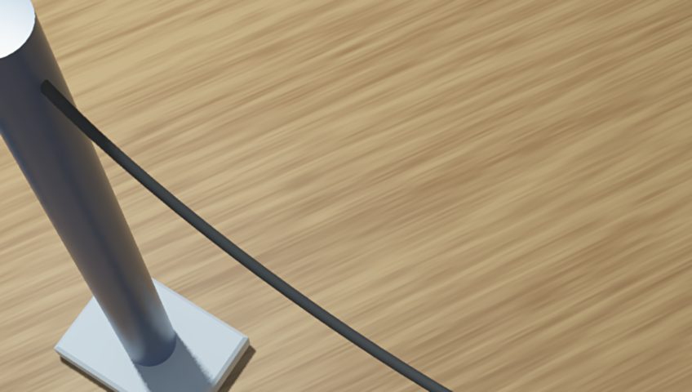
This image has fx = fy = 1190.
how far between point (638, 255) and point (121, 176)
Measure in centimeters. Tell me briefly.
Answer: It's about 29.6 cm.
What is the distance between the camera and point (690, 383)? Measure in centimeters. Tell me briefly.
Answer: Its depth is about 62.9 cm.
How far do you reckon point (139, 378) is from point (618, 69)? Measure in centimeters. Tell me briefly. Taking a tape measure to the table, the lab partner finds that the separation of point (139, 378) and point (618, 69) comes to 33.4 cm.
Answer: Based on your figure, 33.4 cm.
